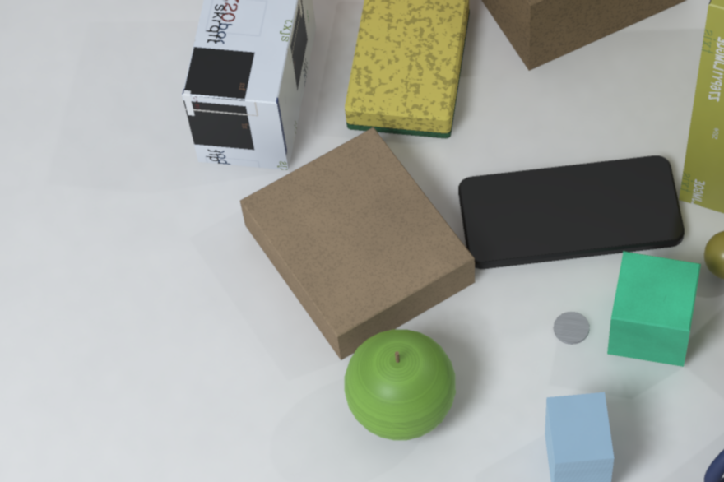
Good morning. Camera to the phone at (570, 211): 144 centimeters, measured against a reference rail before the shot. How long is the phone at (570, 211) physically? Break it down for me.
Distance = 144.0 cm (from the question)
Edges: (463, 224), (677, 199)
Size in the image = √((677 - 463)² + (224 - 199)²) = 215 px
Focal length ≈ 1950 px
Real size = distance × size in the image / focal length = 144.0 × 215 / 1950 = 15.9 cm
